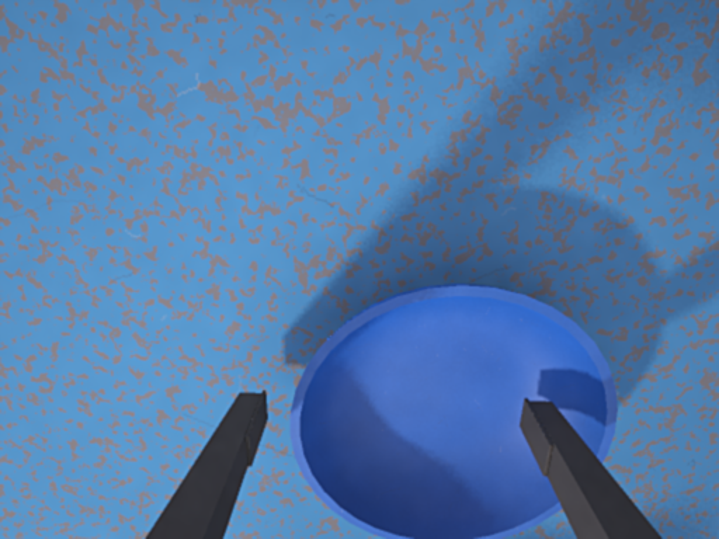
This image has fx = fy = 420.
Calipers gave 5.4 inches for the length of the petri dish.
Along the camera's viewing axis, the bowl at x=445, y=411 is 6 inches out.
